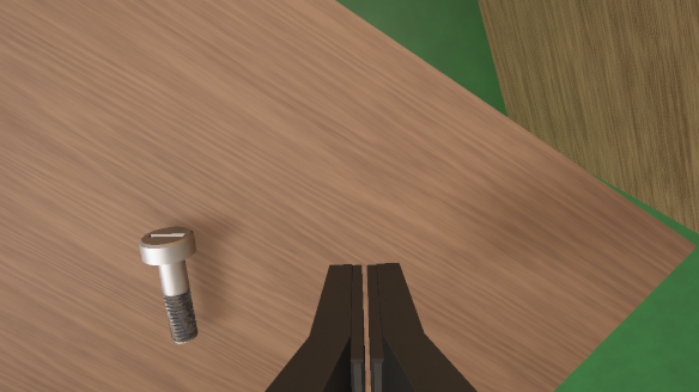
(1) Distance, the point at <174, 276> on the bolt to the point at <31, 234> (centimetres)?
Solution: 5.2 centimetres
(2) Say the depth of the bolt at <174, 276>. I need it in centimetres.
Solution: 13.2 centimetres
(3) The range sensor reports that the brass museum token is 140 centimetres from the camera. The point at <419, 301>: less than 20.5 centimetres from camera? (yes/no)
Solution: yes
